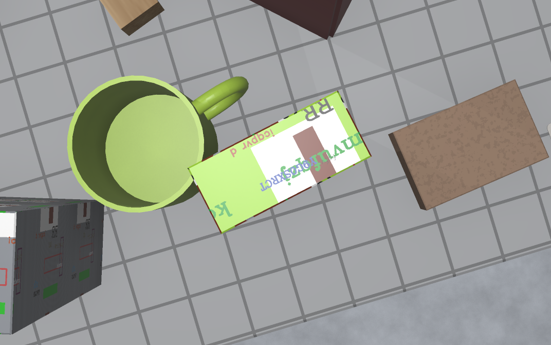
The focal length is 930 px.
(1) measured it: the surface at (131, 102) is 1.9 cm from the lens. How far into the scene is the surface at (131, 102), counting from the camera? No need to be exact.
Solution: I think there's been a mix-up: it looks like 66 cm, not 1.9 cm.
